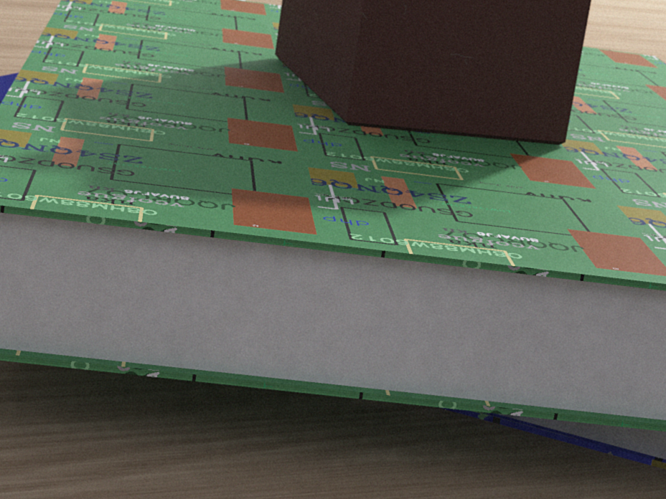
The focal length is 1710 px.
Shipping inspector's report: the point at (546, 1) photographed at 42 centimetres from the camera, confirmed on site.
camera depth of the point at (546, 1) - 42 centimetres.
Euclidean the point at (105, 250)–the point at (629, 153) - 17 centimetres.
